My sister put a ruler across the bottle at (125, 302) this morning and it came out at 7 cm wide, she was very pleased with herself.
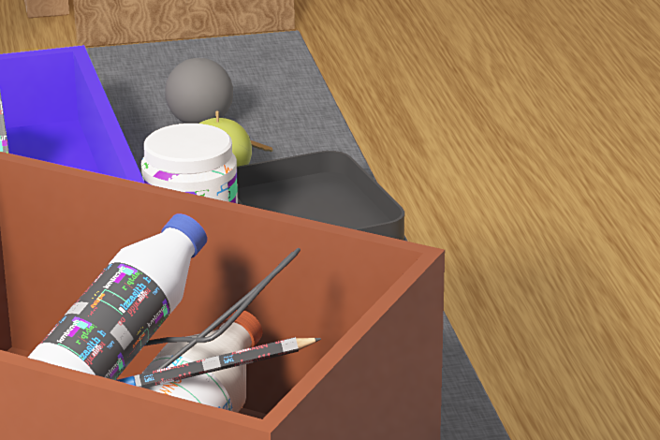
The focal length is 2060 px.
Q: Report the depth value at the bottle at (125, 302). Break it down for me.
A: True size ≈ 7.0 cm (your figure)
Endpoints: (97, 276), (157, 328)
Apparent size = √((157 - 97)² + (328 - 276)²) = 79 px
Distance = focal length · true size / apparent size = 2060 · 7.0 / 79 = 182.5 cm
